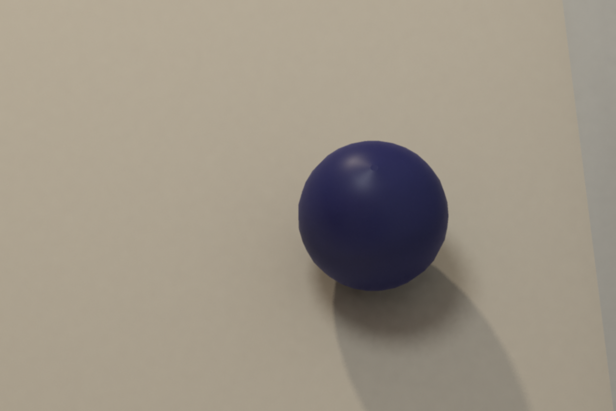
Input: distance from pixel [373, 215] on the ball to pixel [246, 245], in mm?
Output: 63 mm
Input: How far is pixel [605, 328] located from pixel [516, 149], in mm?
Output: 80 mm
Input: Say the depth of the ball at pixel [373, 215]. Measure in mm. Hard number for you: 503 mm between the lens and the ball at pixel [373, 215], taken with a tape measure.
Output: 503 mm
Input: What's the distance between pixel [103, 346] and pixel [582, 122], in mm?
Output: 185 mm
